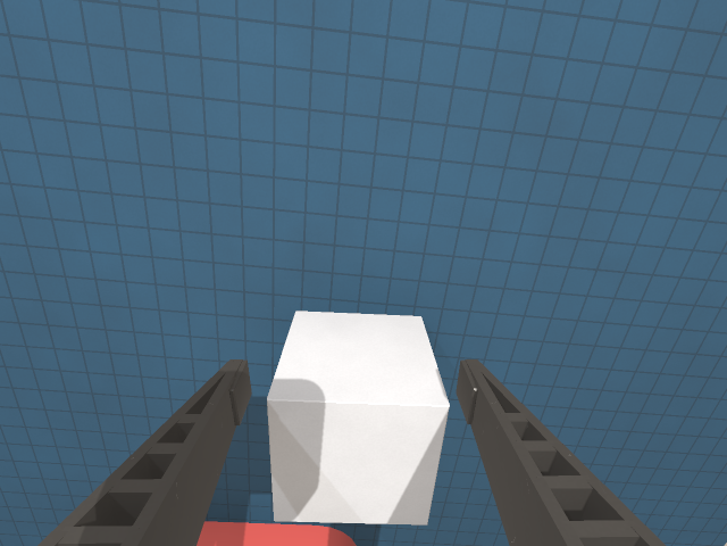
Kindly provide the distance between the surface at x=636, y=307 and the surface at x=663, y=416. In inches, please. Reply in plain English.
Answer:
It comes to 3.1 in.
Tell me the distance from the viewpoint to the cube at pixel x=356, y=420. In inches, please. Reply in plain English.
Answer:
Estimated at 4.9 in.
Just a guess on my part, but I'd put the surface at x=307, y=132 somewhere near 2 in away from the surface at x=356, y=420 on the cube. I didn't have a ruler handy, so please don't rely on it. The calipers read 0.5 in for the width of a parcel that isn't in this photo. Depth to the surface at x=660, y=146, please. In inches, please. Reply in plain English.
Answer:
Looks like 5.9 in.
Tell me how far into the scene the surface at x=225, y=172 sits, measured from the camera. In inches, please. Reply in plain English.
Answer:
Looks like 6 in.
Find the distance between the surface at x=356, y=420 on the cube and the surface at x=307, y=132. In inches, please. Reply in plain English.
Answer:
The distance is about 4.3 in.
